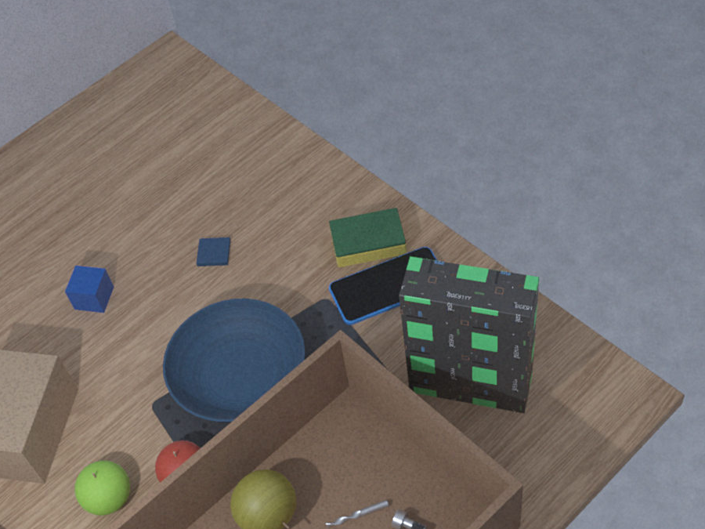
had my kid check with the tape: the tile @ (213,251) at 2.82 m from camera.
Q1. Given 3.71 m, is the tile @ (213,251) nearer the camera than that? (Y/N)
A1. Y

